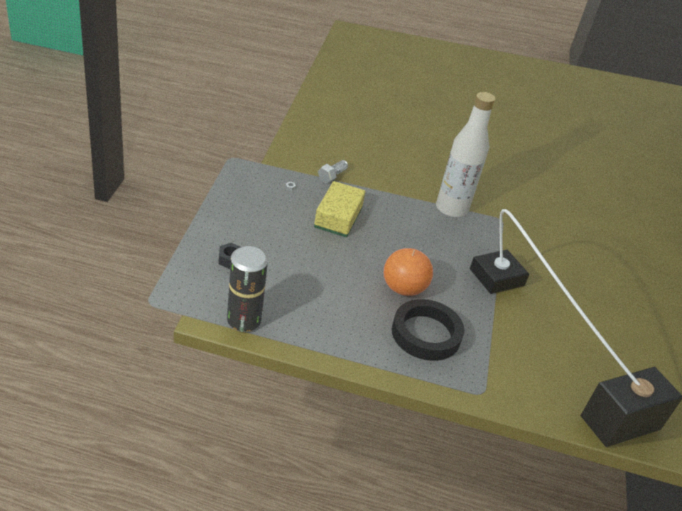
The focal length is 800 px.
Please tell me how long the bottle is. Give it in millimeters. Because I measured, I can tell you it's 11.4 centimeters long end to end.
114 millimeters

